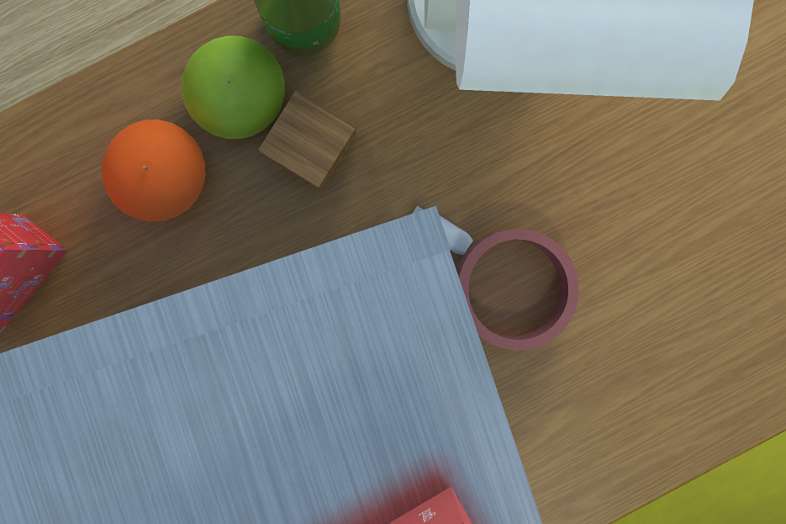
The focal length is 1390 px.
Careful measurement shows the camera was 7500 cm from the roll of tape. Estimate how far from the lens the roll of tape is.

Roughly 106.6 cm. The 7500 cm figure must have the wrong number or unit.

